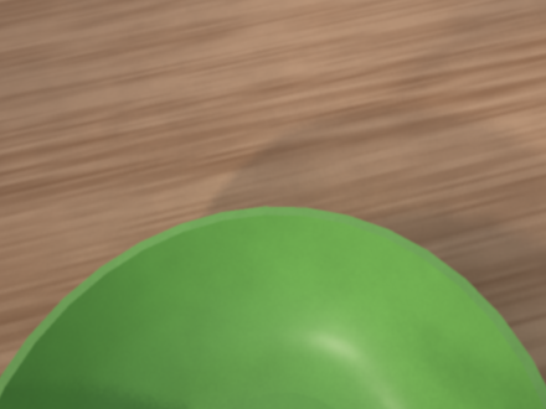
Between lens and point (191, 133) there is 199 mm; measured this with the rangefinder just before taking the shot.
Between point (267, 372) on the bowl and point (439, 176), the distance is 81 mm.
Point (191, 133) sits 199 mm from the camera.
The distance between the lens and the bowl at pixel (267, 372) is 151 mm.
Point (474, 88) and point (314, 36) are 65 mm apart.
